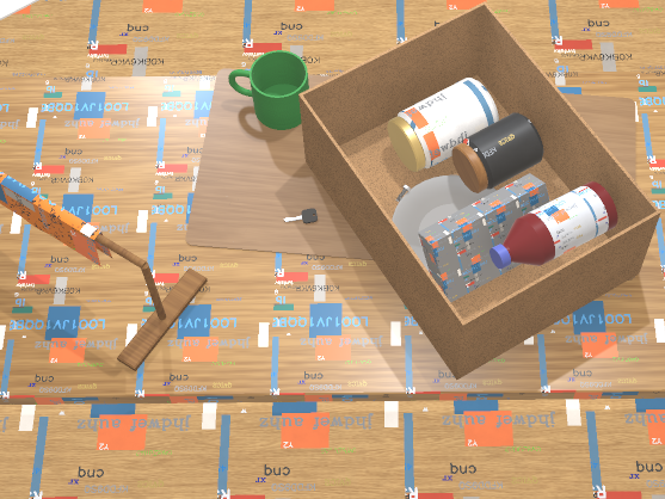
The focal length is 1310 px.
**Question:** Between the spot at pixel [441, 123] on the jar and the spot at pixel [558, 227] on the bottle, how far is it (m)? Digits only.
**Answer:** 0.24

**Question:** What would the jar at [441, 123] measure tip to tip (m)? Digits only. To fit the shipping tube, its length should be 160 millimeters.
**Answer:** 0.15

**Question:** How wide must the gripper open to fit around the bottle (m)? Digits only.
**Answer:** 0.07

